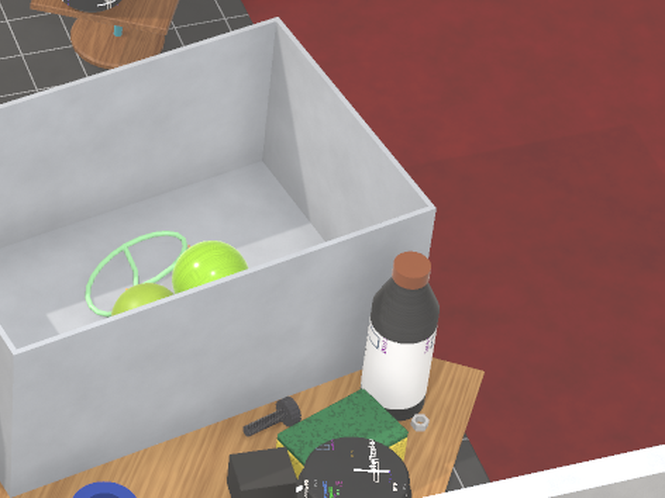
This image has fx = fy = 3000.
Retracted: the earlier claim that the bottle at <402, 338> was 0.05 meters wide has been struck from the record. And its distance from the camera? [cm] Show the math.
Real size ≈ 5.4 cm
Endpoints: (368, 331), (435, 340)
Size in the image = √((435 − 368)² + (340 − 331)²) = 68 px
Distance = focal length × real size / size in the image = 3000 × 5.4 / 68 = 238.2 cm
